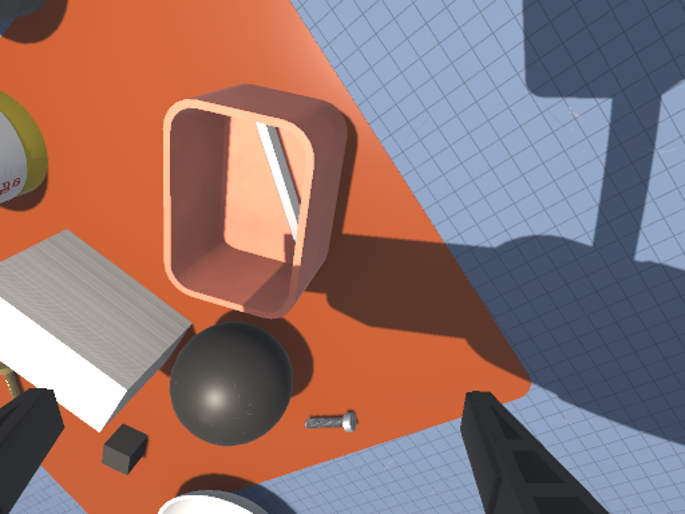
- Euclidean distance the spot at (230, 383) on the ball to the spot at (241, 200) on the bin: 9.4 cm
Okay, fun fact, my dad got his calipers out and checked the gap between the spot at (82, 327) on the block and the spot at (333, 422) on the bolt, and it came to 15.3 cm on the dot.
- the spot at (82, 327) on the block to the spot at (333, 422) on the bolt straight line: 15.3 cm
